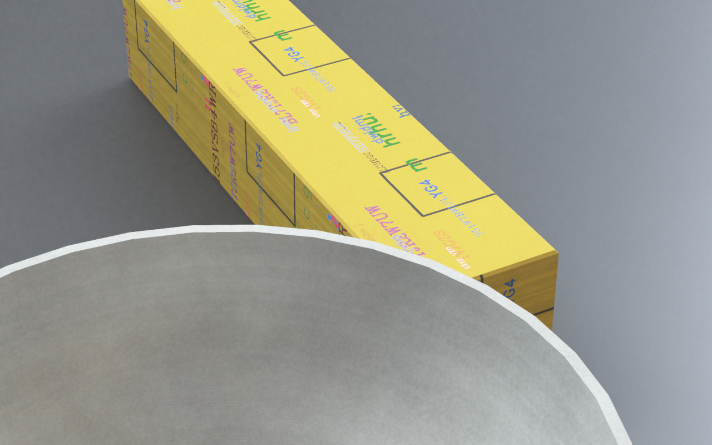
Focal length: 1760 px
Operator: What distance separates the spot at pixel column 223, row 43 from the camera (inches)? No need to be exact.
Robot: Somewhere near 22 in.
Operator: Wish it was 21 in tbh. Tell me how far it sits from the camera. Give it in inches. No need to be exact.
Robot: Its depth is about 22 in.
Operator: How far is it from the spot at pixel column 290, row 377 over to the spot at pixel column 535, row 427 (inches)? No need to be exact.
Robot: Estimated: 3 in.
